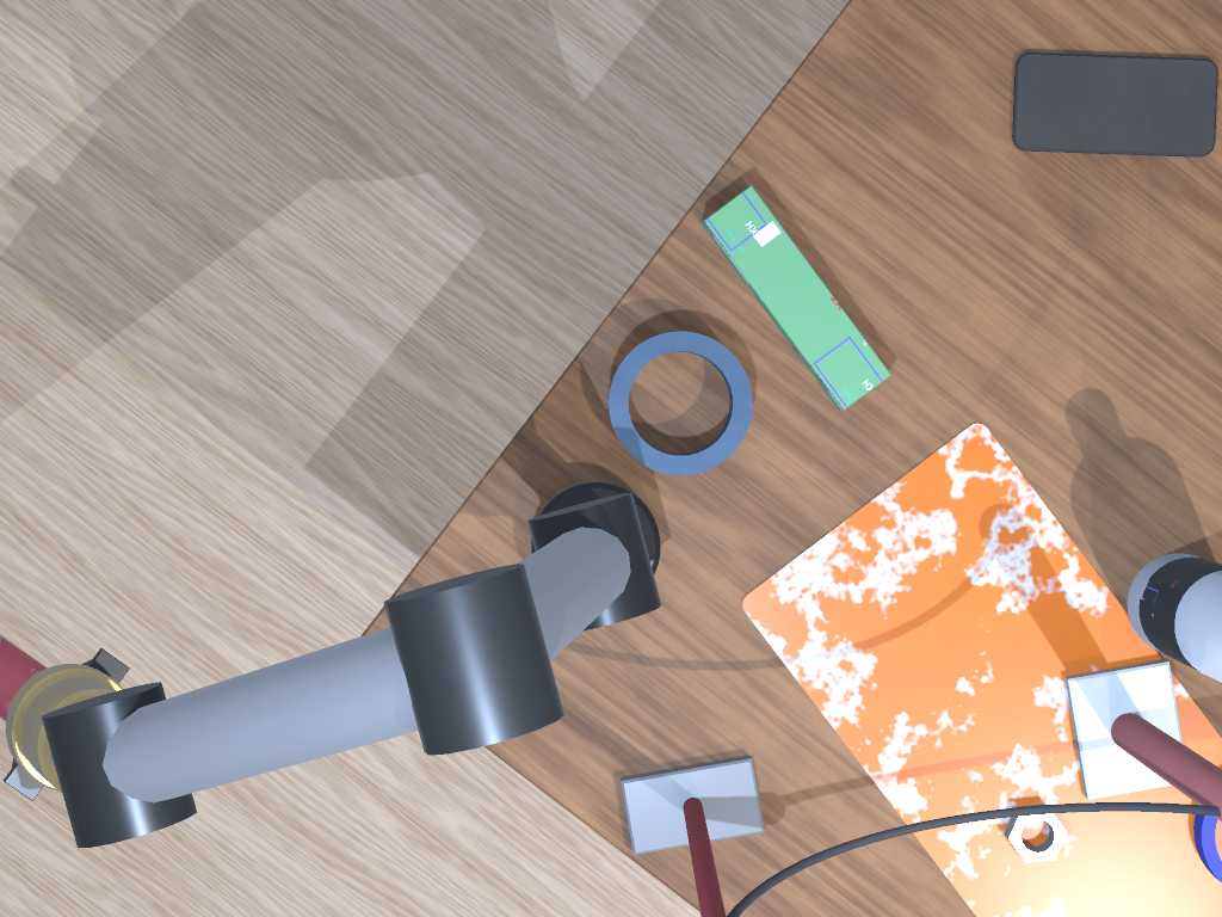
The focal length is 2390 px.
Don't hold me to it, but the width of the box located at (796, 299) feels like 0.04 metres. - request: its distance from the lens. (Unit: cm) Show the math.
True size ≈ 4.4 cm
Endpoints: (771, 317), (820, 281)
Size in the image = √((820 − 771)² + (317 − 281)²) = 61 px
Distance = focal length × true size ÷ size in the image = 2390 × 4.4 ÷ 61 = 172.4 cm
